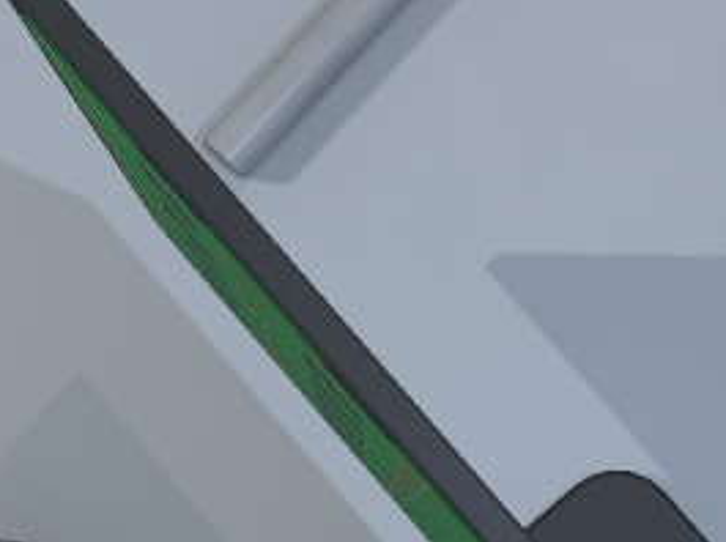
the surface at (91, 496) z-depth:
88 centimetres.
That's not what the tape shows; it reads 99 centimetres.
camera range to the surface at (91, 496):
99 centimetres.
